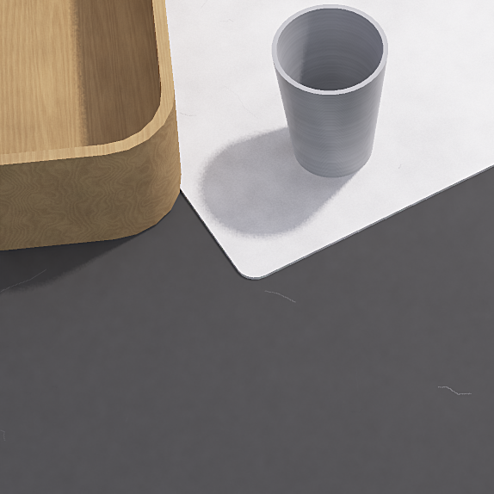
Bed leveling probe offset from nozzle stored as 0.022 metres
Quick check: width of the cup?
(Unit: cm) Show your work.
Depth ≈ 230.2 cm
Opposite edges: (278, 82), (380, 98)
Apparent size = √((380 - 278)² + (98 - 82)²) = 103 px
Focal length ≈ 3900 px
Physical size = depth · apparent size / focal length = 230.2 · 103 / 3900 = 6.1 cm
